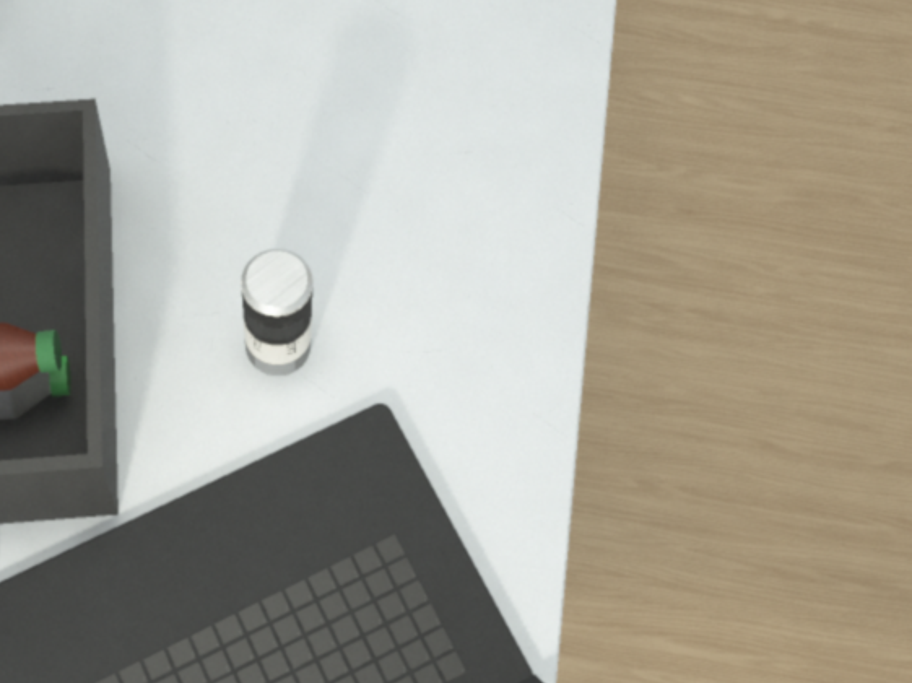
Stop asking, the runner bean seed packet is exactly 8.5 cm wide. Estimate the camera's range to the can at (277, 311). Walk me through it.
Actual span: about 5.0 cm
Edges: (243, 312), (311, 312)
Apparent span = 311 - 243 = 68 px
Focal length: about 1570 px
Distance = focal length * actual span / apparent span = 1570 * 5.0 / 68 = 115.4 cm
